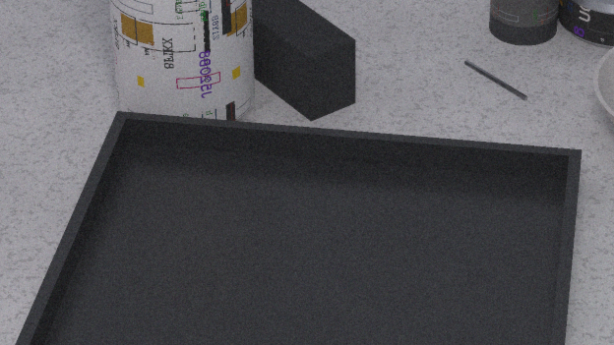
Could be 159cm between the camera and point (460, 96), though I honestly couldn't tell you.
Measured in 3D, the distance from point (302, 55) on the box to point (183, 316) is 22cm.
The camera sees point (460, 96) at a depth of 129cm.
